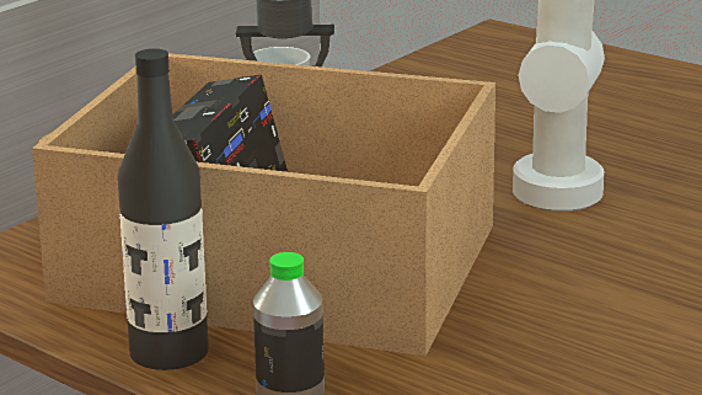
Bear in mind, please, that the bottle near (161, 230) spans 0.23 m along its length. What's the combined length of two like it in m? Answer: It works out to 0.46 m.
